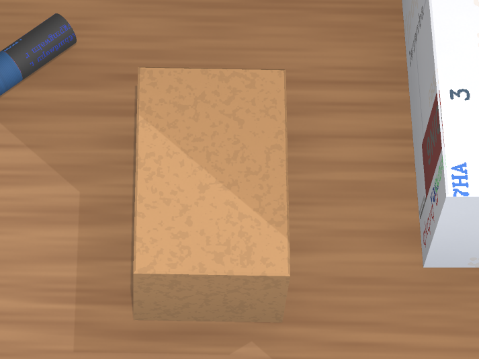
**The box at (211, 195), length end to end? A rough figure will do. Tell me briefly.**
It measures roughly 0.09 metres.

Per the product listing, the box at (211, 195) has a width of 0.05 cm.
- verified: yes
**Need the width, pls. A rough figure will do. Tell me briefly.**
It looks closer to 0.05 metres, so I'd double-check that 0.05 cm.

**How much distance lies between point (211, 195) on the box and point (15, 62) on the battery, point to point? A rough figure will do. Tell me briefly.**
0.11 metres or so.

